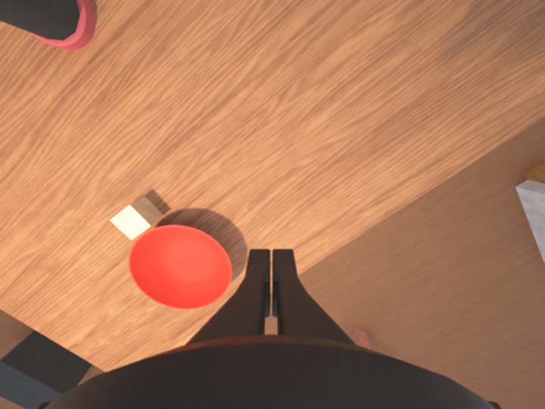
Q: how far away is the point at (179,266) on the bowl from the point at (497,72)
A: 64.2 cm.
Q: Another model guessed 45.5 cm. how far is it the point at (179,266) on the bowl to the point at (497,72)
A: 64.2 cm.
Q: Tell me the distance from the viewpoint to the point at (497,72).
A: 33.3 cm.
